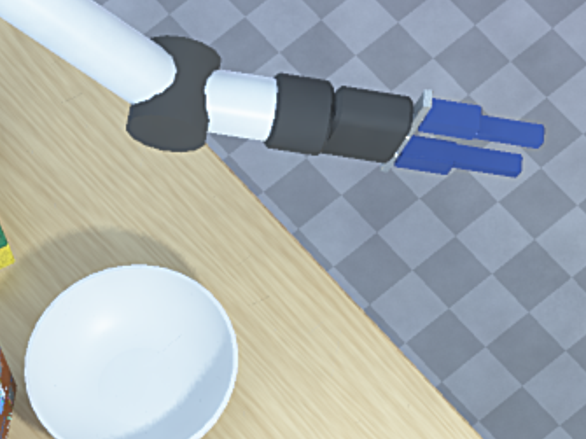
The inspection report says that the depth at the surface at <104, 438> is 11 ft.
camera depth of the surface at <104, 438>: 11 ft
